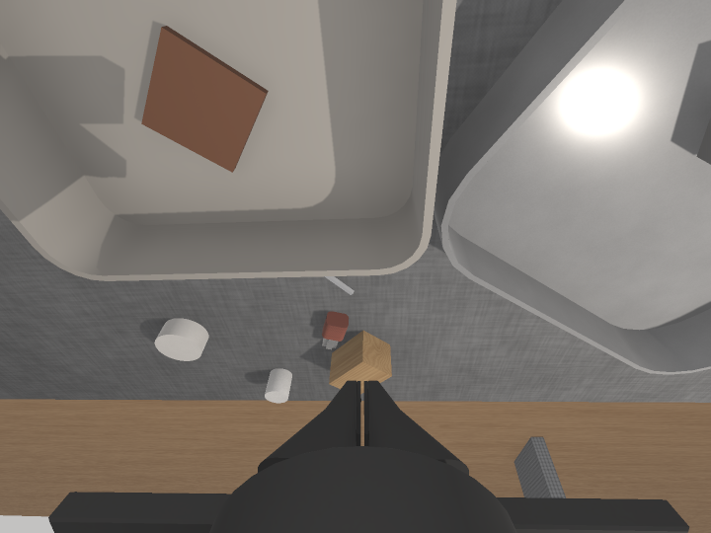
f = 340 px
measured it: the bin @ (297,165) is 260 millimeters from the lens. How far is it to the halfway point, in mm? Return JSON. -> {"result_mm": 130}
